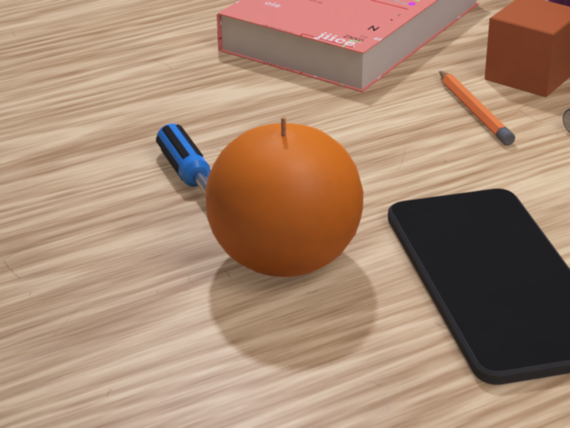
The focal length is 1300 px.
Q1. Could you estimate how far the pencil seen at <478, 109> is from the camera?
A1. About 824 mm.

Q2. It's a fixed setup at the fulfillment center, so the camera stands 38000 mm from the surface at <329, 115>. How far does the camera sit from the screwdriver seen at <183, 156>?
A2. About 756 mm.

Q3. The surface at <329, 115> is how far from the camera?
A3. Roughly 834 mm. The 38000 mm figure must have the wrong number or unit.

